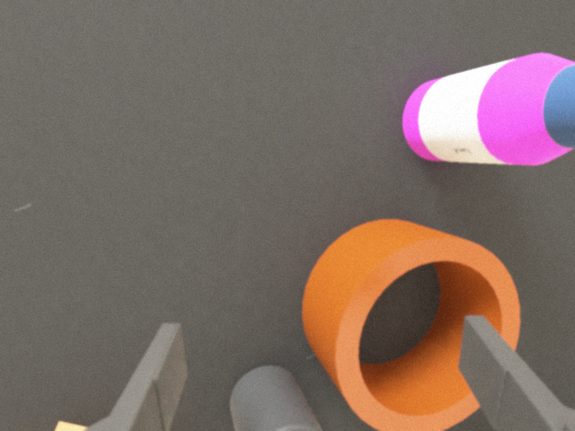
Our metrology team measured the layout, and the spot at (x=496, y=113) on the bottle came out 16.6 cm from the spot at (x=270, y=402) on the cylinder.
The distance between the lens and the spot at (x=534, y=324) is 28 cm.
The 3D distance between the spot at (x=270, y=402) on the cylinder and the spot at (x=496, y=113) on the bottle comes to 16.6 cm.
